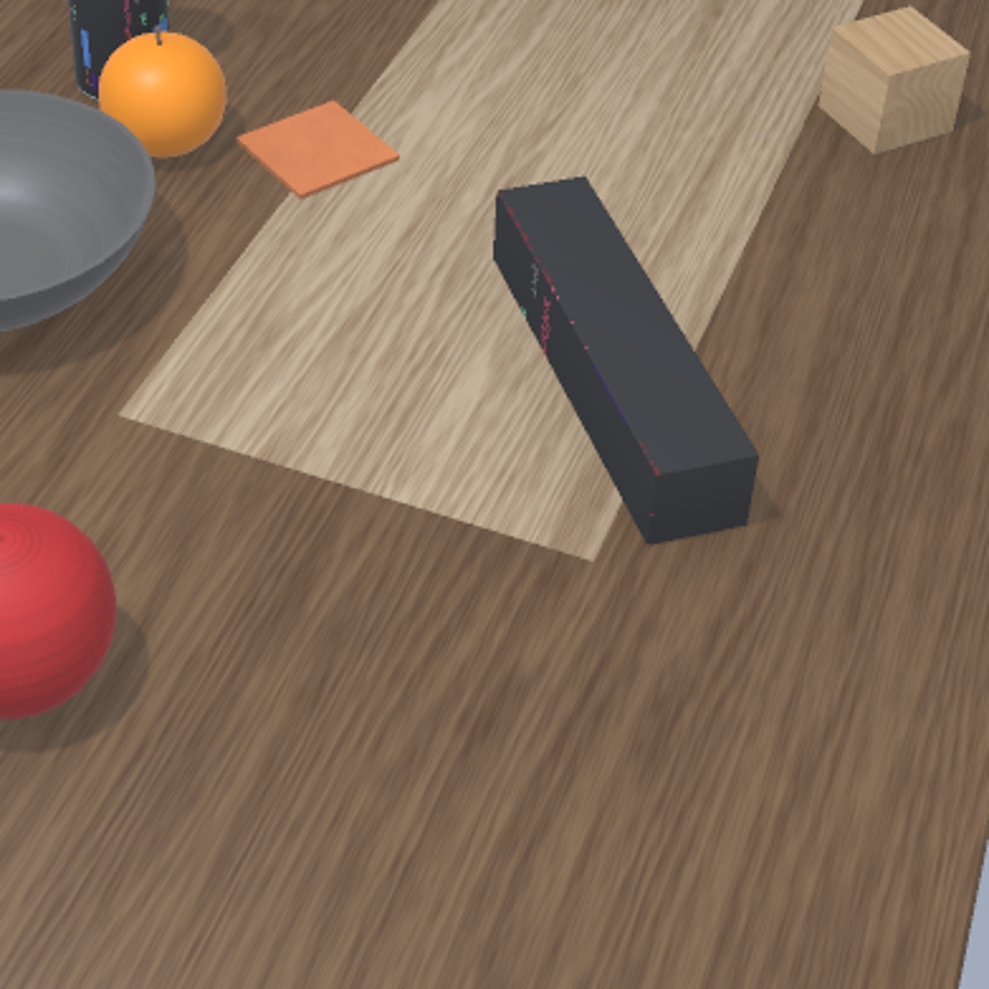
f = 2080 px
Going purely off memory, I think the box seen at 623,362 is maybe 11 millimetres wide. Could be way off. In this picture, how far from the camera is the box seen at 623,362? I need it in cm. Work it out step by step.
Physical size ≈ 5.8 cm
Opposite edges: (563, 389), (678, 326)
Apparent size = sqrt((678 - 563)^2 + (389 - 326)^2) = 131 px
Depth = focal length * physical size / apparent size = 2080 * 5.8 / 131 = 92.1 cm
